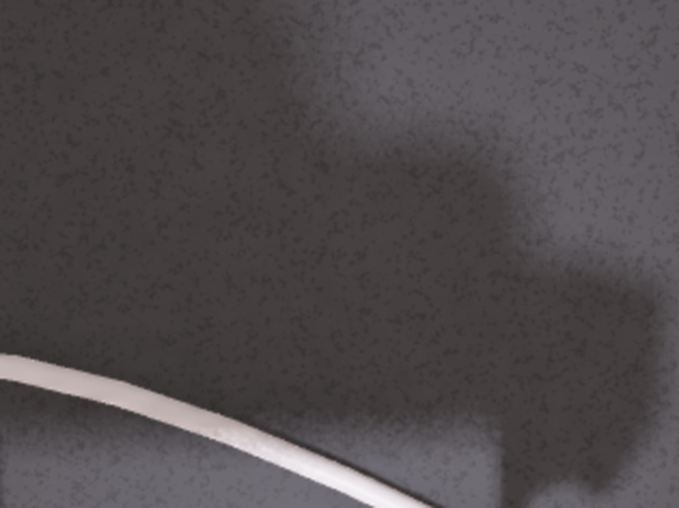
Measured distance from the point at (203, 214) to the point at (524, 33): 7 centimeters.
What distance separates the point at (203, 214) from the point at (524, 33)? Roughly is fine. From the point at (203, 214) to the point at (524, 33) it is 7 centimeters.
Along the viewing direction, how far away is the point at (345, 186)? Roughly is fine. The camera is separated from the point at (345, 186) by 17 centimeters.
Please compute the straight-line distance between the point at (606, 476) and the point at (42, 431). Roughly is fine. Straight-line distance, the point at (606, 476) to the point at (42, 431): 11 centimeters.
